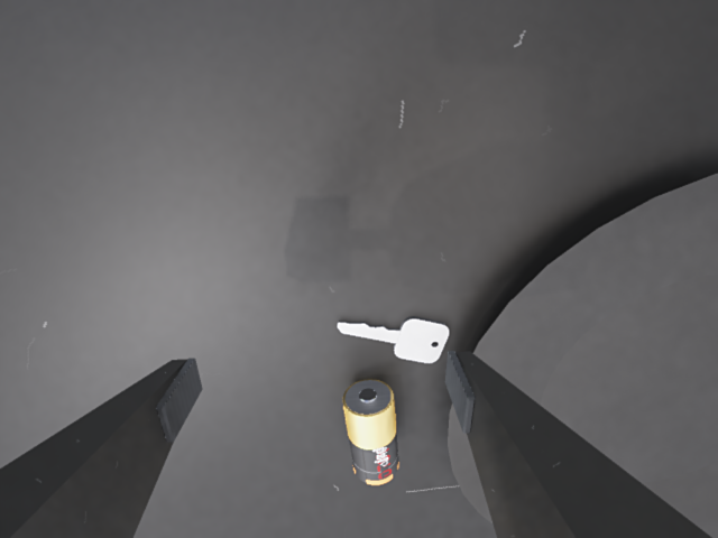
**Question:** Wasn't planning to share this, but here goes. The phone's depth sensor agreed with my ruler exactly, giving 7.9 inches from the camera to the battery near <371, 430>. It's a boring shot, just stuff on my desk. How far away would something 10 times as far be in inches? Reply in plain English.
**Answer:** Going by the figure you gave, it's 79 inches.

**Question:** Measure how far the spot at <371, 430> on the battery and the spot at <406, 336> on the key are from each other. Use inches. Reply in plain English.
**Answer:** 2.2 inches

